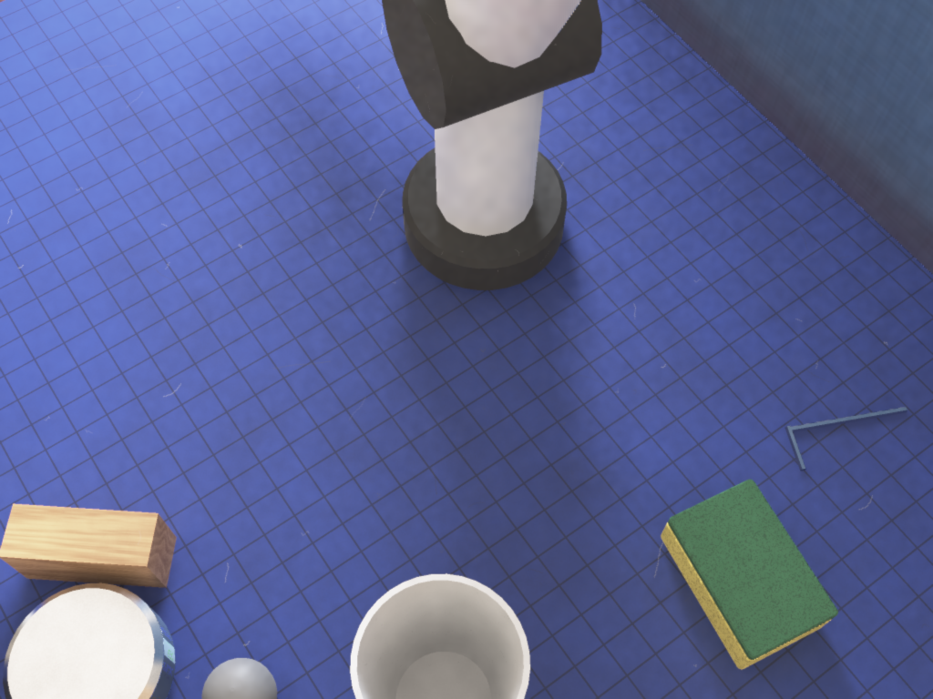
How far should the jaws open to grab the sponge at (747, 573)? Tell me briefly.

About 63 mm across.

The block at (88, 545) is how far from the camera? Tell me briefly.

It's 586 mm away.

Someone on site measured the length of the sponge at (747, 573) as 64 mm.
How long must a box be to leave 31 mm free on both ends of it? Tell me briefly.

It works out to 126 mm.

